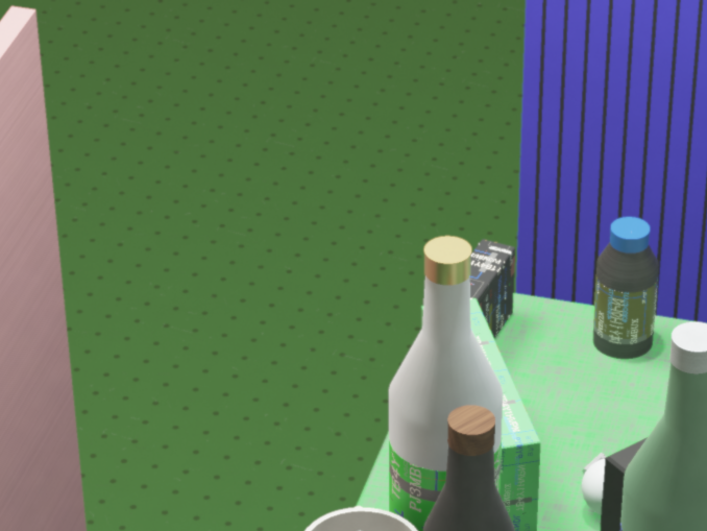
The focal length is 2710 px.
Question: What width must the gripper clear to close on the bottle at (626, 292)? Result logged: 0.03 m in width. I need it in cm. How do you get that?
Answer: Actual span = 3.0 cm (as stated)
There's nothing to calculate: the width is 3.0 cm.
